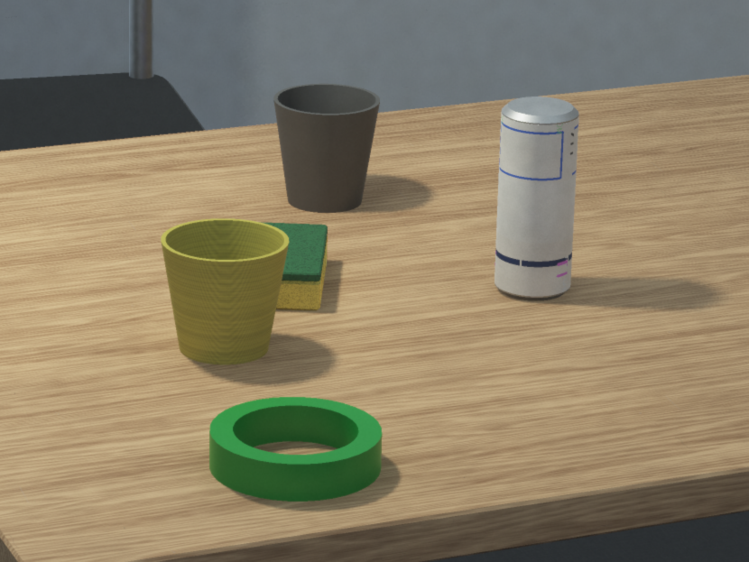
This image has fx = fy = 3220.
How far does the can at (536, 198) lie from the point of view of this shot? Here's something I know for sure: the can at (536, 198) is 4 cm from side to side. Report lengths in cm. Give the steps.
Physical size ≈ 4.0 cm (as stated)
Edge pixels: (498, 197), (574, 200)
Size in the image = sqrt((574 - 498)^2 + (200 - 197)^2) = 76 px
Depth = focal length * physical size / size in the image = 3220 * 4.0 / 76 = 169.5 cm
